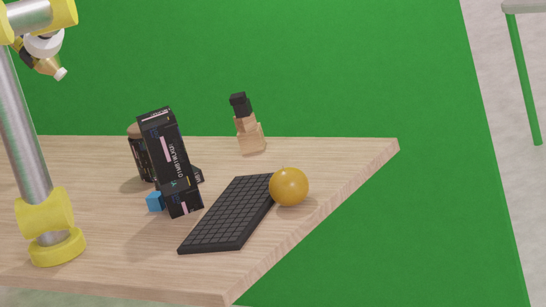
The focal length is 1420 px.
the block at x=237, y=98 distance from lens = 10 ft
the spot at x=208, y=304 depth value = 8 ft
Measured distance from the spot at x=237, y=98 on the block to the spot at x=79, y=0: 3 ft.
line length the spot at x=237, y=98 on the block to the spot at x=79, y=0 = 3 ft
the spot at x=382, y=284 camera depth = 12 ft
